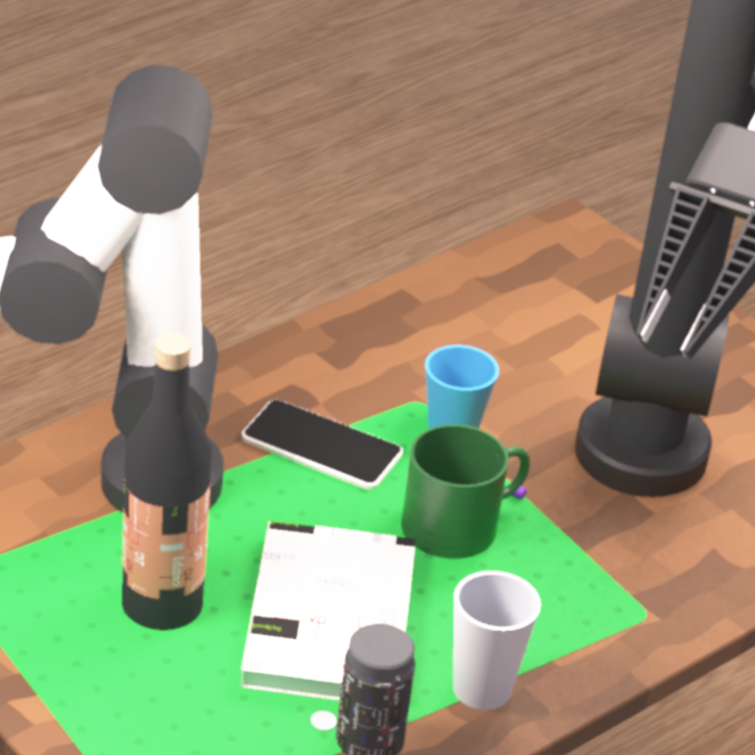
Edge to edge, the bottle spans 7 cm.
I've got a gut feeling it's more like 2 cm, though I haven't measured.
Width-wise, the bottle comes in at 7 cm.
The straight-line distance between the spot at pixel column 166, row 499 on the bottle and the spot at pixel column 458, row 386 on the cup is 46 cm.
